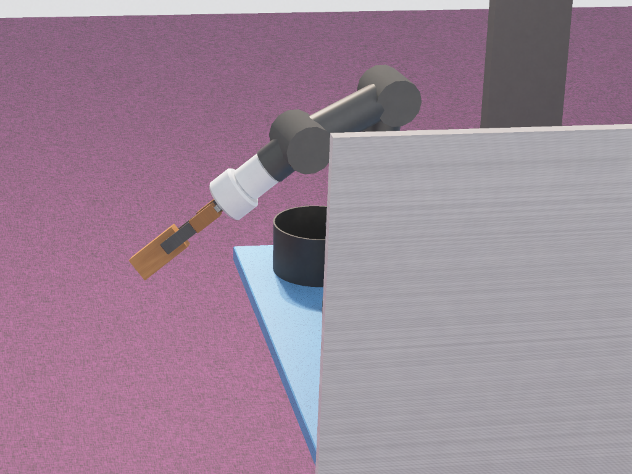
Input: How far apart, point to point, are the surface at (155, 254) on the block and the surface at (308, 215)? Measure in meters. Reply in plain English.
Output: They're about 0.5 meters apart.
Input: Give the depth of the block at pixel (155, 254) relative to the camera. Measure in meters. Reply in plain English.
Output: It's 3.53 meters away.
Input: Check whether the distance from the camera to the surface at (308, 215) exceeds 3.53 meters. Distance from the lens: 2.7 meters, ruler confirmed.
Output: Nope
